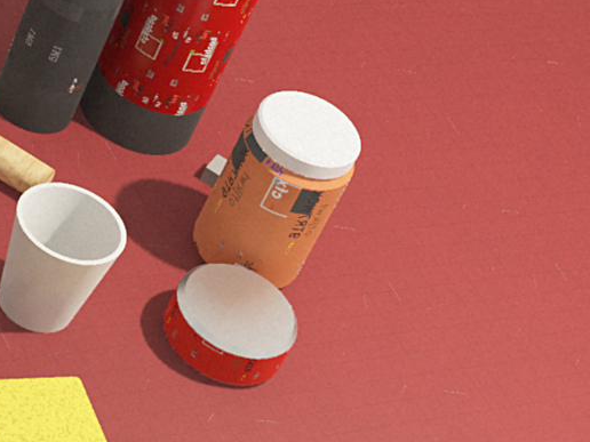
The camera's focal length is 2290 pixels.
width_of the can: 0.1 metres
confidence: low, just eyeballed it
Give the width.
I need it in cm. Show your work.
Distance from the camera ~ 149.2 cm
Endpoints: (172, 296), (287, 353)
Span in pixels = sqrt((287 - 172)**2 + (353 - 296)**2) = 128 px
Physical span = distance from the camera * span in pixels / focal length = 149.2 * 128 / 2290 = 8.3 cm
